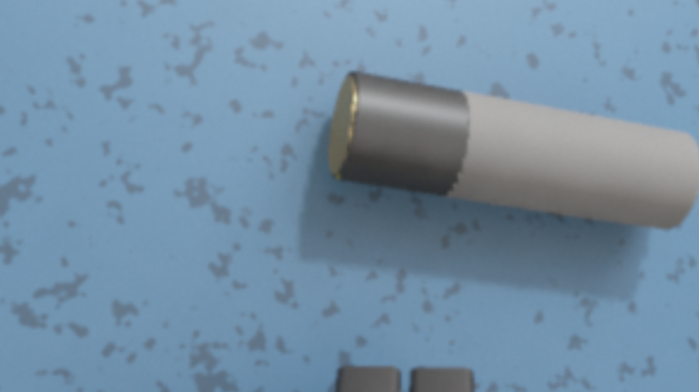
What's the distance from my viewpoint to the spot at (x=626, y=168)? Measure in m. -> 0.13 metres.
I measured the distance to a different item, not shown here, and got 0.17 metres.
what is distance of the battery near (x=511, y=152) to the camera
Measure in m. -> 0.127 metres.
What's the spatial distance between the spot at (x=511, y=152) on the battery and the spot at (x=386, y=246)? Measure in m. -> 0.022 metres.
